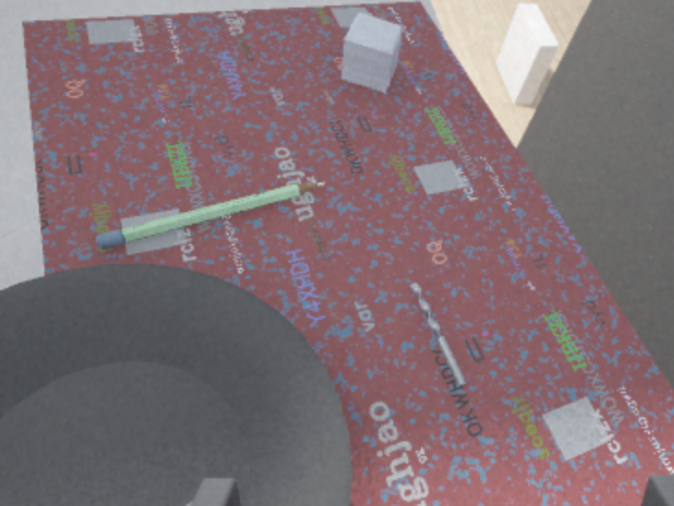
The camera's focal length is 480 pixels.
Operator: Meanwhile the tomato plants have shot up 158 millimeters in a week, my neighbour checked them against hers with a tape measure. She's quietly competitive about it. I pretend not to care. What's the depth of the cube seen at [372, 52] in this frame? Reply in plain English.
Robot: Along the camera's viewing axis, the cube seen at [372, 52] is 303 millimeters out.
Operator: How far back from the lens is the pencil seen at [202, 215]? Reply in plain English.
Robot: The camera depth at the pencil seen at [202, 215] is 251 millimeters.
